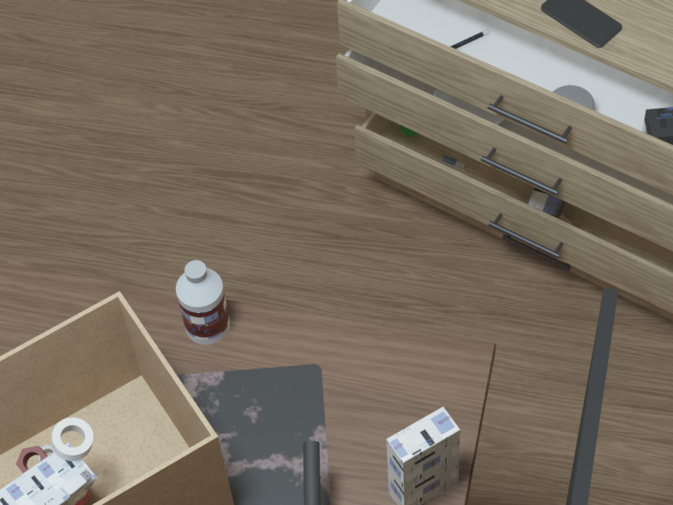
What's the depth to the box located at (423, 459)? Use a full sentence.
The distance between the lens and the box located at (423, 459) is 2.11 meters.
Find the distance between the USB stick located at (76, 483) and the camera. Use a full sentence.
The scene depth at the USB stick located at (76, 483) is 2.1 meters.
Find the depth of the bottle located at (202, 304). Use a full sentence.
The z-distance from the camera to the bottle located at (202, 304) is 2.29 meters.
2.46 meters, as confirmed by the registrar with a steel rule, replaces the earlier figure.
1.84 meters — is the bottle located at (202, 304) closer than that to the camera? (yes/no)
no
